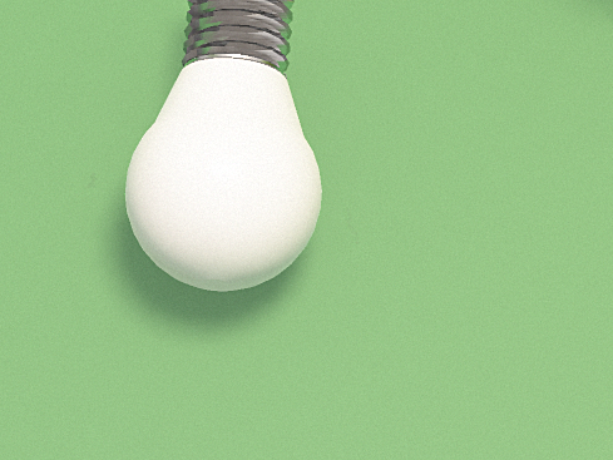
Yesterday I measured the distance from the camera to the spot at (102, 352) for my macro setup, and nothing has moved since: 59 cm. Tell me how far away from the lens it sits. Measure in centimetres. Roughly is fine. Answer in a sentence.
The distance from the camera to the spot at (102, 352) is 59 cm.
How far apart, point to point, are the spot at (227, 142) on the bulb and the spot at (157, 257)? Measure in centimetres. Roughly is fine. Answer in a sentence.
A straight line from the spot at (227, 142) on the bulb to the spot at (157, 257) would be 2 cm long.
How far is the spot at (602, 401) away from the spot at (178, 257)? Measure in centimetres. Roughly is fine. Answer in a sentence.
Measured in 3D, the distance from the spot at (602, 401) to the spot at (178, 257) is 7 cm.
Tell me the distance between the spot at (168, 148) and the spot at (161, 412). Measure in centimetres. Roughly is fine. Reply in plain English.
Straight-line distance, the spot at (168, 148) to the spot at (161, 412): 4 cm.
